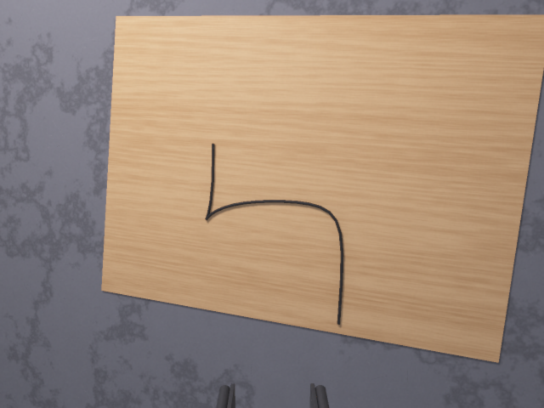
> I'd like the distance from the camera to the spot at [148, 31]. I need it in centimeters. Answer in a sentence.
That's 39.7 cm.
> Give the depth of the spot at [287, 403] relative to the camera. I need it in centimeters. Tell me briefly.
Roughly 39.1 cm.
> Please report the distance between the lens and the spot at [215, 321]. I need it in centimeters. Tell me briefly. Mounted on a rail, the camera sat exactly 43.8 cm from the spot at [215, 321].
43.8 cm, going by the figure you gave.
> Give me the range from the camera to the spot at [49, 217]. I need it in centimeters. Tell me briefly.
48.1 cm.
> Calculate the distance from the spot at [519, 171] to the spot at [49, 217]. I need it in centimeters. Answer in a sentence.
It comes to 57.9 cm.
